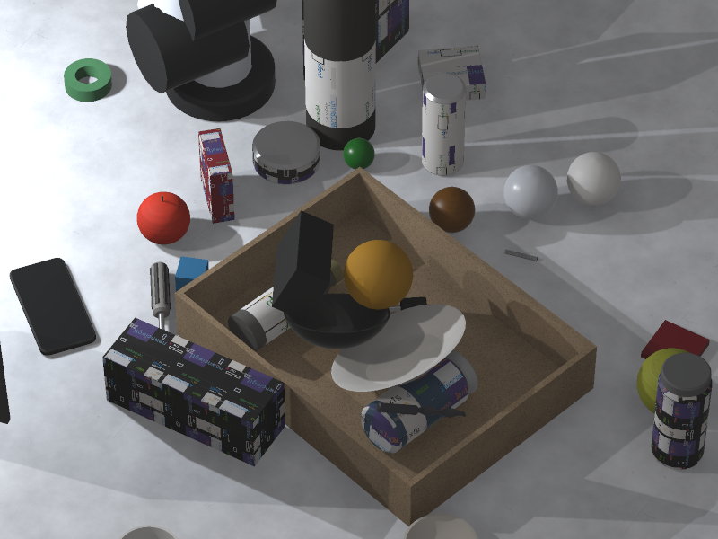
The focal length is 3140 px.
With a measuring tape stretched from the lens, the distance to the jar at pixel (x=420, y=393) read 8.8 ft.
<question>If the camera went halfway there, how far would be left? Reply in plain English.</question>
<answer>That comes to 4.4 ft.</answer>
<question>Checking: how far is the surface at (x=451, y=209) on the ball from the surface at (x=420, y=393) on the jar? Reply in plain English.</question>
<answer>0.8 ft</answer>
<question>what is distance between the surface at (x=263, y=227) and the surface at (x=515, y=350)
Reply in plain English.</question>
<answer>It comes to 0.9 ft.</answer>
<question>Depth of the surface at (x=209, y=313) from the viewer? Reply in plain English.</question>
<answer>Depth: 9.2 ft.</answer>
